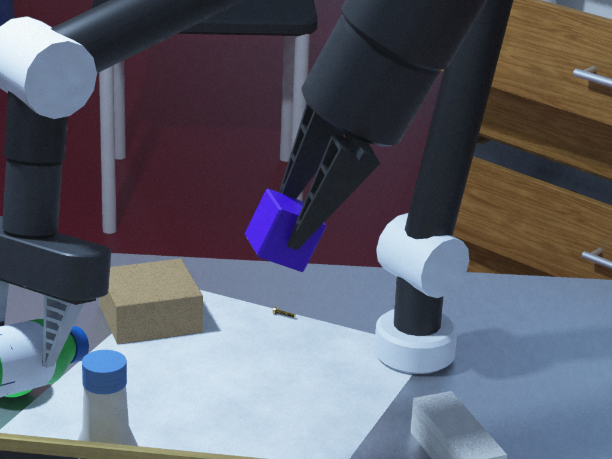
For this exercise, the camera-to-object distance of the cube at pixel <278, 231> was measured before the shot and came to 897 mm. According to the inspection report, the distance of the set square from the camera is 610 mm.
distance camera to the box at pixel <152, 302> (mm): 1467
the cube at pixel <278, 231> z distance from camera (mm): 897
